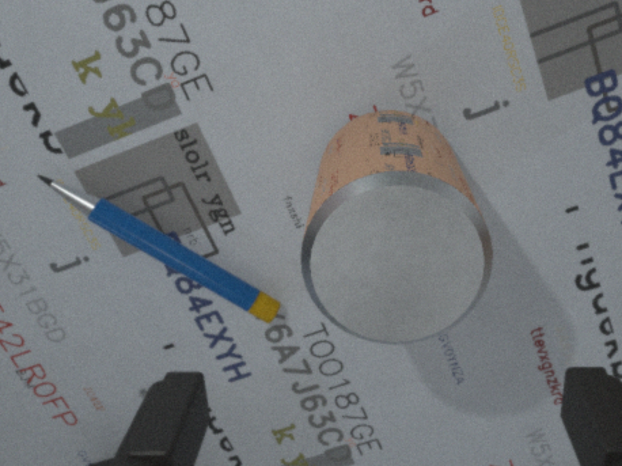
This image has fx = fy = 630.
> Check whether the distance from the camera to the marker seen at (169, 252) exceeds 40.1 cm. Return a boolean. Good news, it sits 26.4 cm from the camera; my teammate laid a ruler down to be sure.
false
